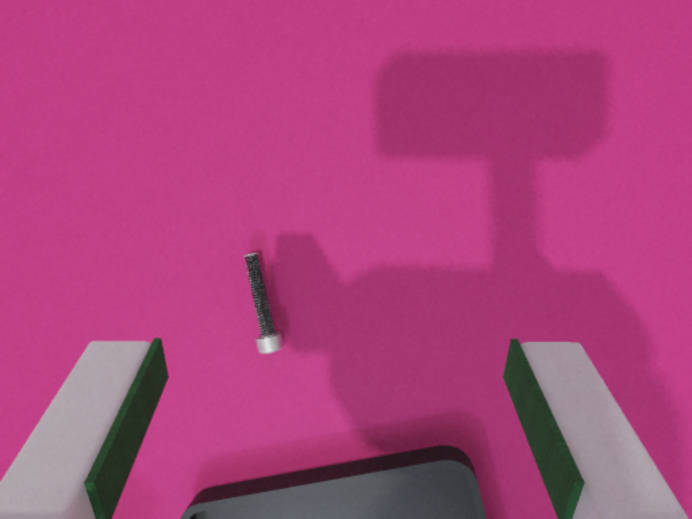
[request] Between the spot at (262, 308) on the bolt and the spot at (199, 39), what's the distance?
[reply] 101 mm
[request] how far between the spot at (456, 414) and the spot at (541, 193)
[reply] 86 mm
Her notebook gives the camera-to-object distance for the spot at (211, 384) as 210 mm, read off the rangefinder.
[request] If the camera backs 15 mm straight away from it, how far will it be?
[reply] 225 mm
